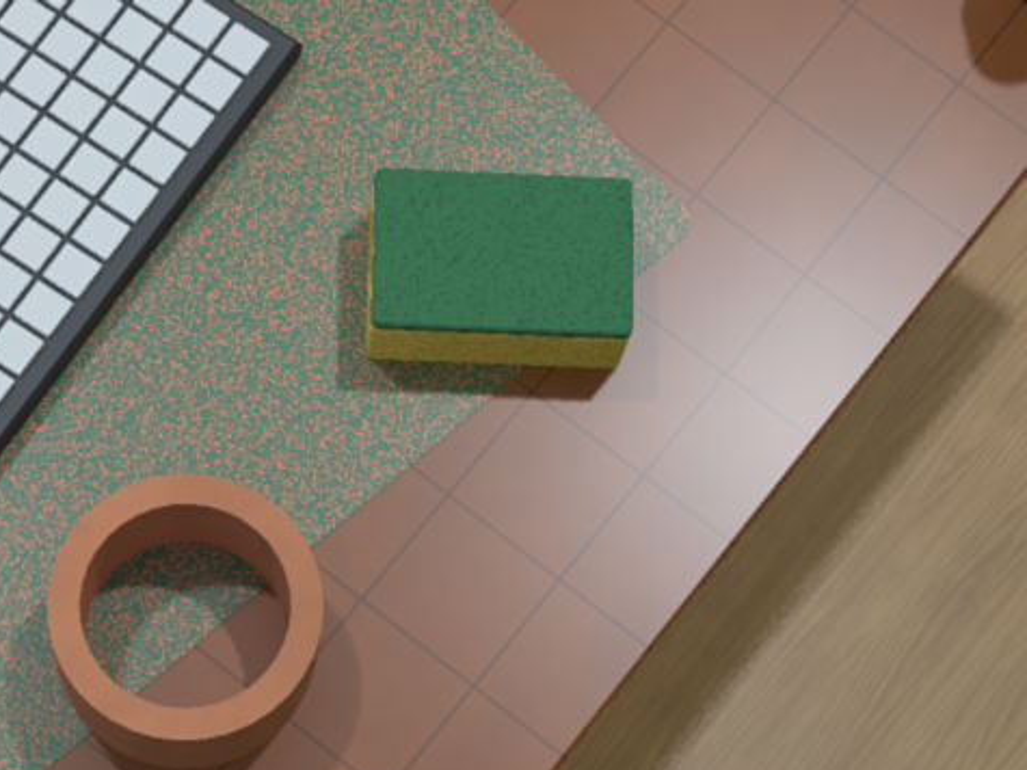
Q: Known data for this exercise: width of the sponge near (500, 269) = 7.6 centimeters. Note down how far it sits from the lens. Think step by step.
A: True size ≈ 7.6 cm (your figure)
Opposite edges: (368, 262), (631, 273)
Size in pixels = √((631 - 368)² + (273 - 262)²) = 263 px
Focal length ≈ 2880 px
Depth = focal length × true size / size in pixels = 2880 × 7.6 / 263 = 83.2 cm
